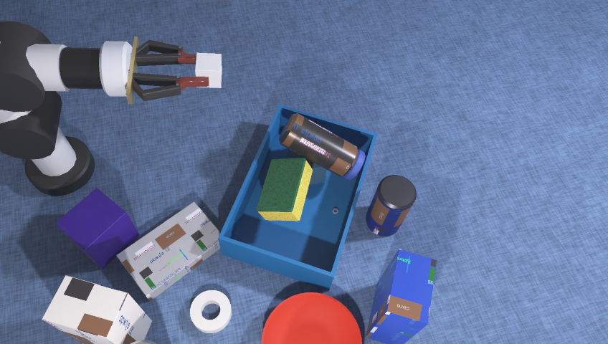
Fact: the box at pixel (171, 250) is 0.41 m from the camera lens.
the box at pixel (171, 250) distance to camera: 0.41 m
